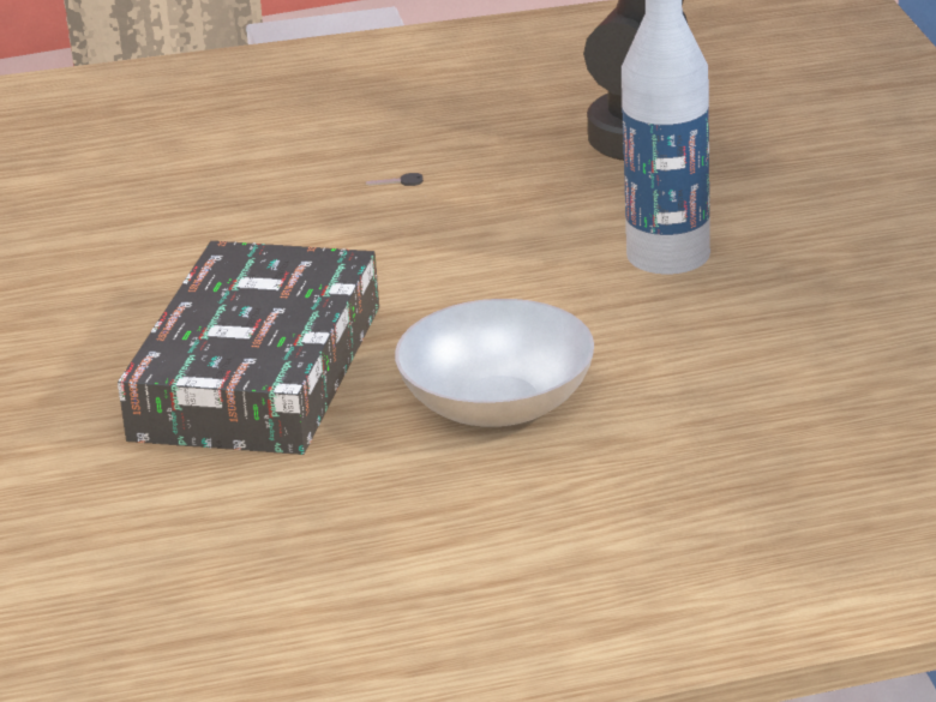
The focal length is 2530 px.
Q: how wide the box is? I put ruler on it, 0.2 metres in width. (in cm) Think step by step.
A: Real size: about 20.0 cm (from the question)
There's nothing to calculate: the width is 20.0 cm.
